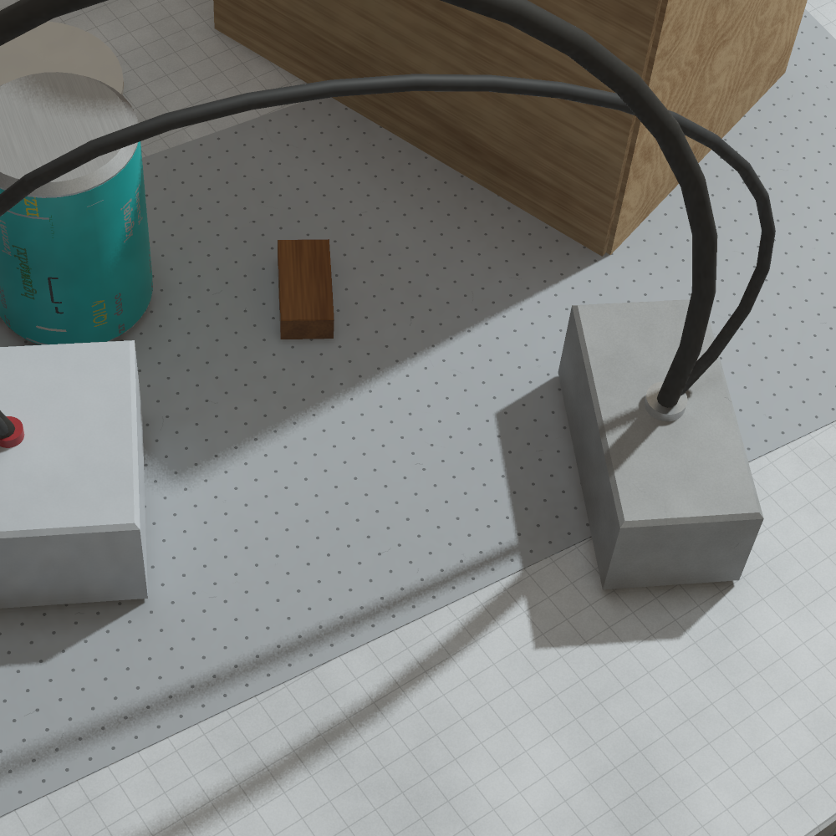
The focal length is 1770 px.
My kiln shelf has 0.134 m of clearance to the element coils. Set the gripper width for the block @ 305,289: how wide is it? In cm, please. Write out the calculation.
Distance from the camera ≈ 83.0 cm
Opposite edges: (278, 290), (331, 288)
Span in pixels = √((331 - 278)² + (290 - 288)²) = 53 px
Physical span = distance from the camera × span in pixels / focal length = 83.0 × 53 / 1770 = 2.5 cm
